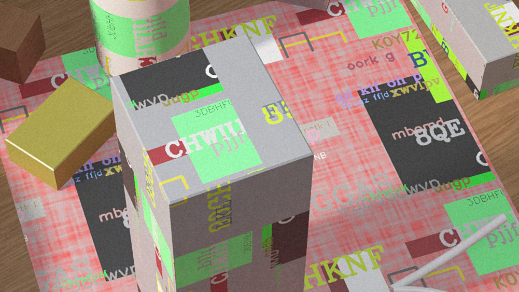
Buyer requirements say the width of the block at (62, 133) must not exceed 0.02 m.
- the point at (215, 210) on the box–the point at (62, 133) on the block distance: 0.24 m
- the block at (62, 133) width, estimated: 0.04 m
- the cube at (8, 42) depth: 0.82 m
